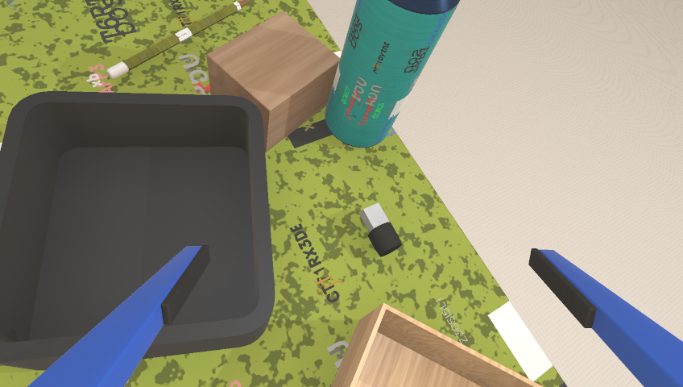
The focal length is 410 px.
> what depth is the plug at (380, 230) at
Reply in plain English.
Depth: 273mm.
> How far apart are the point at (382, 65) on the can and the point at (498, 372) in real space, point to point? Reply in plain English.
Looks like 182mm.
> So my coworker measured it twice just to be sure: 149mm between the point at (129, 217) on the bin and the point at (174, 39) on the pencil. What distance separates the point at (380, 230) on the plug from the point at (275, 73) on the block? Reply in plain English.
Straight line: 124mm.
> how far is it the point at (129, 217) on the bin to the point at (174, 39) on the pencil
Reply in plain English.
It's 149mm, as stated.
